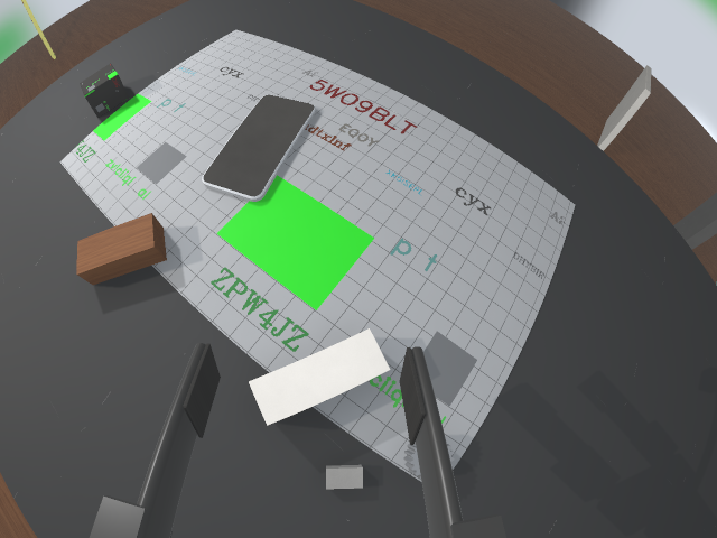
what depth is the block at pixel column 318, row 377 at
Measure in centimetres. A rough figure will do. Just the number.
24
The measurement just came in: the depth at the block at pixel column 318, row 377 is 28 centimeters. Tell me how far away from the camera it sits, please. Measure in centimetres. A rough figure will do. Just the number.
28
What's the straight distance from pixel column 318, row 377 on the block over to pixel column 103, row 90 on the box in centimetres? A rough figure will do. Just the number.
57
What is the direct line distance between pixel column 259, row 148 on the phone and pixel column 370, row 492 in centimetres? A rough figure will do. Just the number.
42
